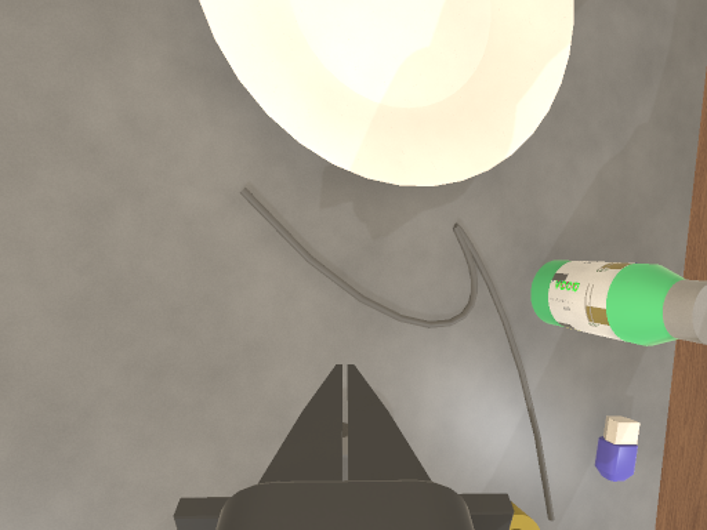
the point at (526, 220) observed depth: 27 cm
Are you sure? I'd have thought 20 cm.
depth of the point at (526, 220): 27 cm
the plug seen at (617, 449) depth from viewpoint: 28 cm
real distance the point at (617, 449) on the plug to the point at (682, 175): 21 cm
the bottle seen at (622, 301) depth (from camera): 21 cm
